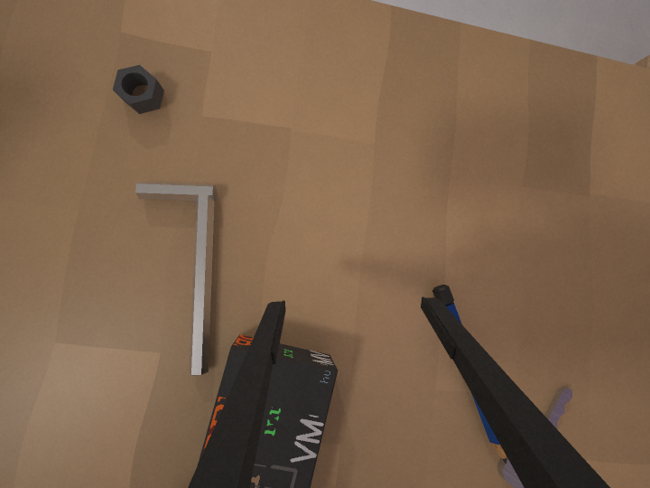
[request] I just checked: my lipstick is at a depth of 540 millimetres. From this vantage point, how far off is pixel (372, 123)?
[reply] 146 millimetres
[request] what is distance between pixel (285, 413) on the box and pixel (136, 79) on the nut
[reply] 156 millimetres
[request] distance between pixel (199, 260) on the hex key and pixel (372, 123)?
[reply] 107 millimetres
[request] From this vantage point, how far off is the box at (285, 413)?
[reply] 108 millimetres
